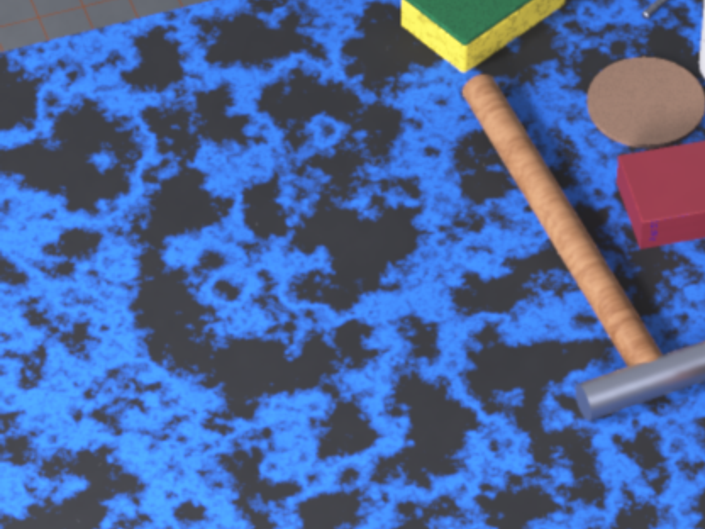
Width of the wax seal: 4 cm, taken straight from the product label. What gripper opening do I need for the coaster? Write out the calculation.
Depth: about 365.7 cm
Edges: (587, 102), (704, 102)
Span in pixels = 704 - 587 = 117 px
Focal length: about 5050 px
Physical span = depth * span in pixels / focal length = 365.7 * 117 / 5050 = 8.5 cm
